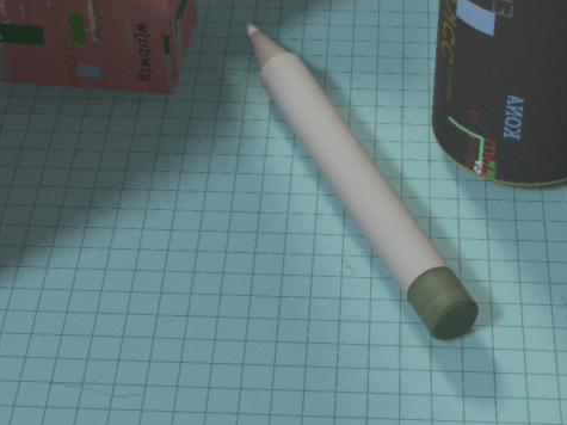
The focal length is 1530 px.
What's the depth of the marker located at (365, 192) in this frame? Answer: 16.5 inches
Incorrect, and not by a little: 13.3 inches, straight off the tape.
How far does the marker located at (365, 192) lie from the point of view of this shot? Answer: 13.3 inches
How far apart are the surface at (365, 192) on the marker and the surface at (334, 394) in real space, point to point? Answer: 2 inches
